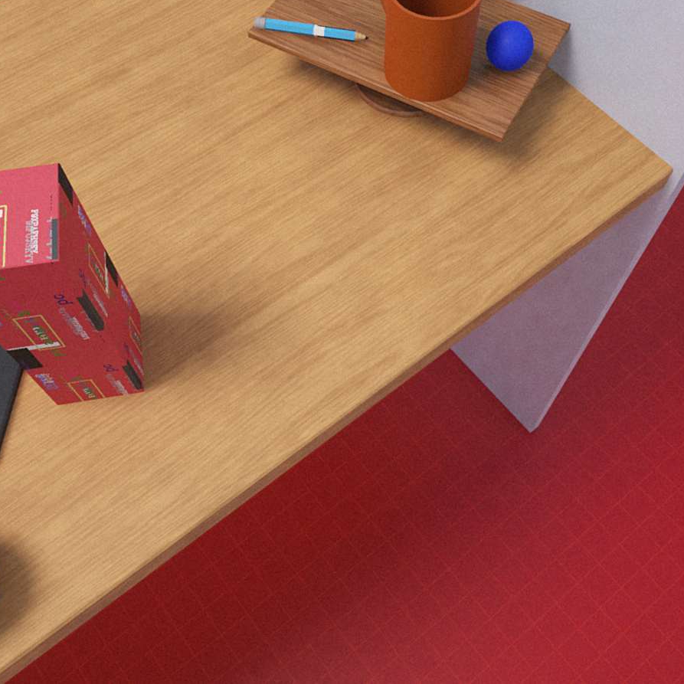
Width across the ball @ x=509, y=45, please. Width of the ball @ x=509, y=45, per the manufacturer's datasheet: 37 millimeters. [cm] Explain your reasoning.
True span = 3.7 cm (as stated)
Answer: 3.7 cm
